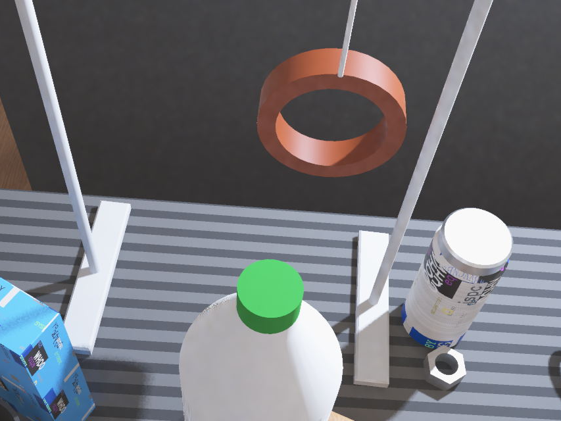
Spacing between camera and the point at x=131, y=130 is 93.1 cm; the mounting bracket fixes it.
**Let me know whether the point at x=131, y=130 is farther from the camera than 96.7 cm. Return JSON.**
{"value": false}

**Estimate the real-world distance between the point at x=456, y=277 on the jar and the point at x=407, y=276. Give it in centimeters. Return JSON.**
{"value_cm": 13.8}

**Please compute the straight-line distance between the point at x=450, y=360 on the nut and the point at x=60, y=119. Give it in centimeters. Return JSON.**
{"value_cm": 36.9}

